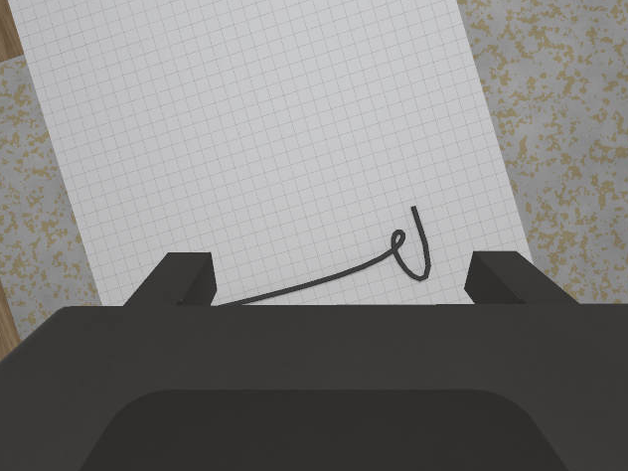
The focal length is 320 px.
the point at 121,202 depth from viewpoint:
0.262 metres.
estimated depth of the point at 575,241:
0.253 metres.
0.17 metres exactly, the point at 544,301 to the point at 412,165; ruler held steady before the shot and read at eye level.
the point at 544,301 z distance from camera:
0.077 metres.
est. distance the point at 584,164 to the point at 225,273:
0.275 metres.
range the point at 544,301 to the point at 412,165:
0.17 metres.
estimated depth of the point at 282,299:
0.237 metres.
